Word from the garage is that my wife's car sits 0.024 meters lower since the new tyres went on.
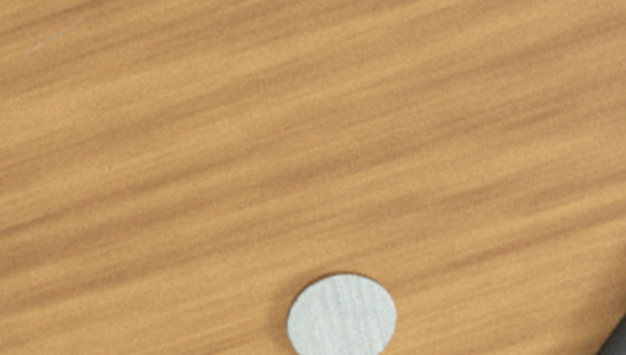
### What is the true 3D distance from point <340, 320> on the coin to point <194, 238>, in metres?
0.03 meters

